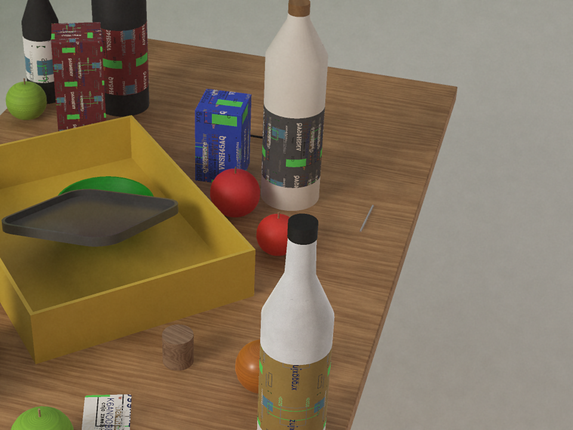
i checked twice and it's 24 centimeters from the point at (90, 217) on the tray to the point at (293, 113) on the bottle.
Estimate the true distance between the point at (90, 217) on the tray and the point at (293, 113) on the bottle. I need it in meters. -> 0.24 m
